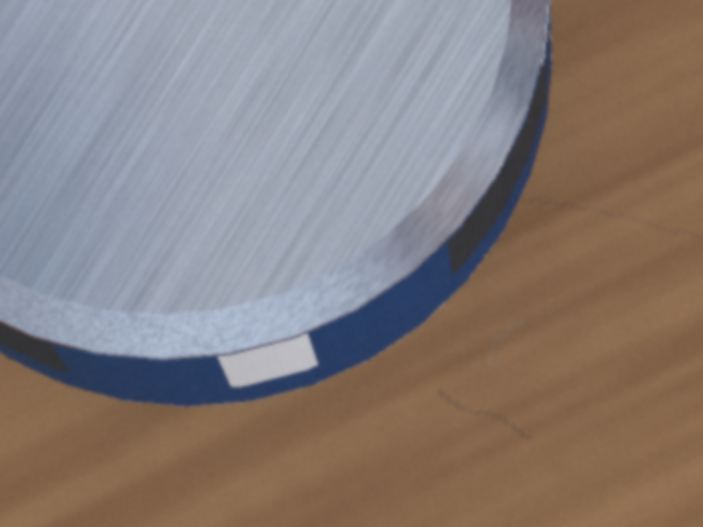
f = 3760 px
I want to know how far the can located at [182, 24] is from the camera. 423 mm
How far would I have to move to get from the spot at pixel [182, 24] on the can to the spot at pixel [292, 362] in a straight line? 41 mm
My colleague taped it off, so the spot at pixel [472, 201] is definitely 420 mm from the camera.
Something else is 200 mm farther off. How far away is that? 620 mm
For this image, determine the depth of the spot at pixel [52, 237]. 418 mm
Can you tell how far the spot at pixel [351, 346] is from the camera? 433 mm
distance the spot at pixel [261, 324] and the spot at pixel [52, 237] 25 mm
